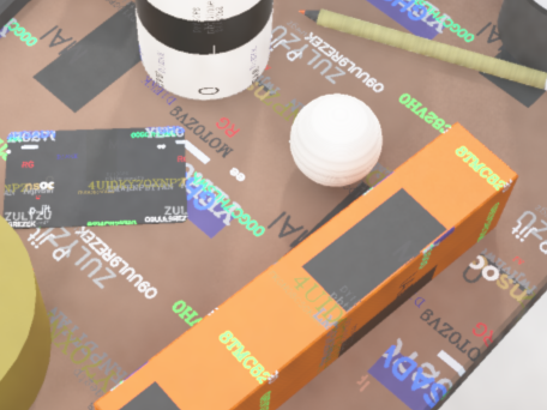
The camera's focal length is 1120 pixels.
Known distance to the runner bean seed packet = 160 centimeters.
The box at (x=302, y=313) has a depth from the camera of 45 centimeters.
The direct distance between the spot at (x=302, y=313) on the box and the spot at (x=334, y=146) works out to 9 centimeters.
